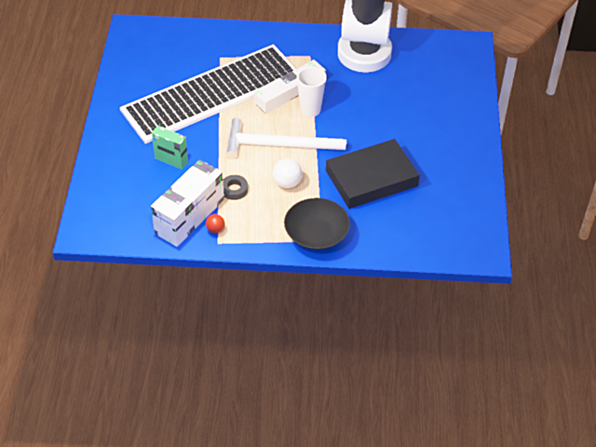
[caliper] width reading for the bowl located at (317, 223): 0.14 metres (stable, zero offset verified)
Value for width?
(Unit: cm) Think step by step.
True size = 14.0 cm (given)
Answer: 14.0 cm
